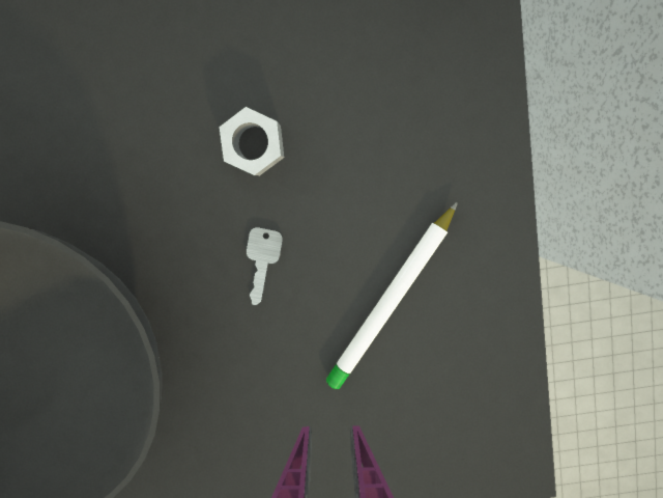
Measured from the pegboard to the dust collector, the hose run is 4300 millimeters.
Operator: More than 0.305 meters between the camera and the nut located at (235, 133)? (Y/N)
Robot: N
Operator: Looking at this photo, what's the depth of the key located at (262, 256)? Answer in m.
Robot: 0.248 meters
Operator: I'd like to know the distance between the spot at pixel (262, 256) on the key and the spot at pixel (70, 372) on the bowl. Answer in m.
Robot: 0.147 meters
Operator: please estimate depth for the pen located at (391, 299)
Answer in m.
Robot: 0.245 meters
